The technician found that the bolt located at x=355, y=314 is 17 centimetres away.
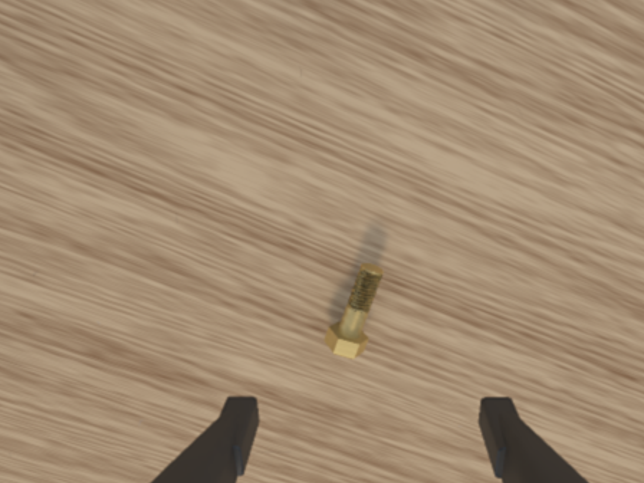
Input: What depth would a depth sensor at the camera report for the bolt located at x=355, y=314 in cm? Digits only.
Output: 17
